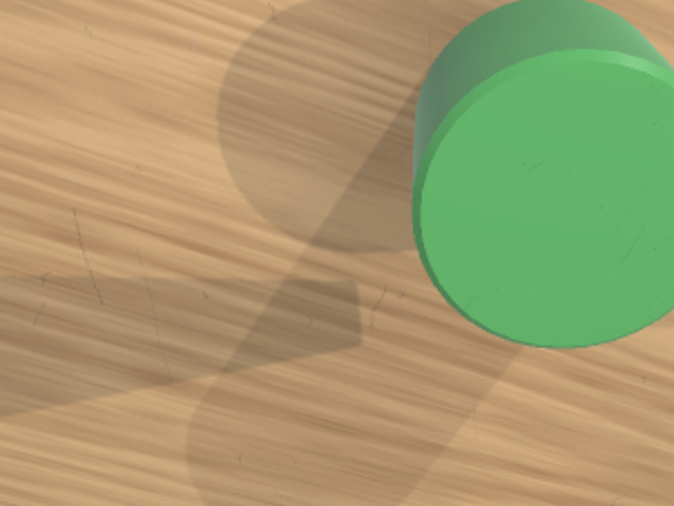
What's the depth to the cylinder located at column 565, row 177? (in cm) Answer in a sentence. Its depth is about 12.7 cm.
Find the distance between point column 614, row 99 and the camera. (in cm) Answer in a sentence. I'd say 12.1 cm.
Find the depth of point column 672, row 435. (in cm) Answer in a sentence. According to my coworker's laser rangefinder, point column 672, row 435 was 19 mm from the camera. About 19.4 cm, going by the photo. Is 19 mm a typo?
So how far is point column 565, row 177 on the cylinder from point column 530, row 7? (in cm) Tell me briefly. About 3.6 cm apart.
